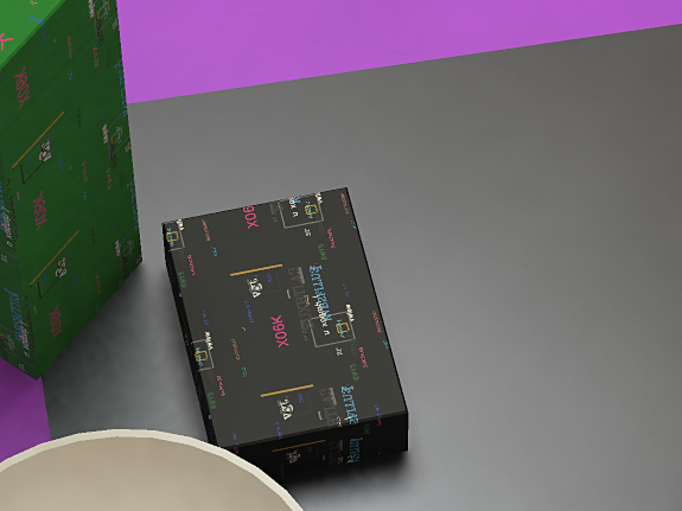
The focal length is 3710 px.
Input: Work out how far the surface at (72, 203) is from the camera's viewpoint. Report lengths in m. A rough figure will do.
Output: Roughly 1.3 meters.
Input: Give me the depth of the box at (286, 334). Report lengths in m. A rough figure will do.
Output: Roughly 1.3 meters.
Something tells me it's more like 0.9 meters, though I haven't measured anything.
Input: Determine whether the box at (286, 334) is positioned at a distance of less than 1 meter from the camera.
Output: No.
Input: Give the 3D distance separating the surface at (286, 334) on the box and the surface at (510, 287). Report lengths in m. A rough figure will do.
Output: Roughly 0.1 meters.
